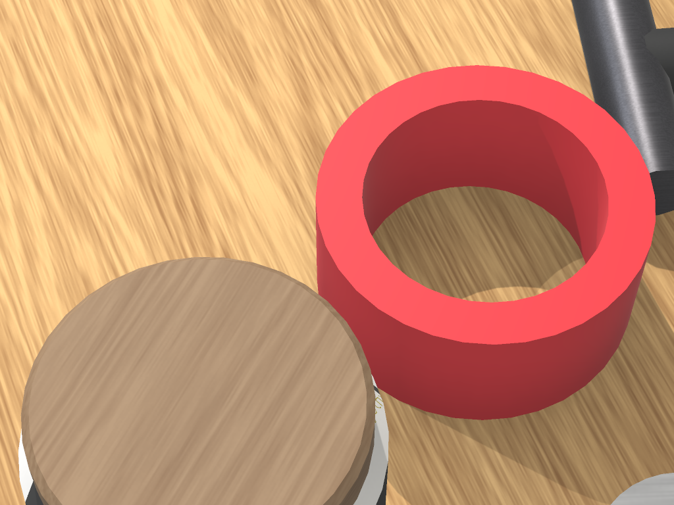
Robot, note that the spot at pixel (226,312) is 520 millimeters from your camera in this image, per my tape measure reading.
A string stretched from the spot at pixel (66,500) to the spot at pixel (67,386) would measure 38 millimeters.
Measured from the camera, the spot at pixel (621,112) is 760 millimeters away.
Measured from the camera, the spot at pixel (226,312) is 520 millimeters away.
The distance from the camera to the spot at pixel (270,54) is 820 millimeters.
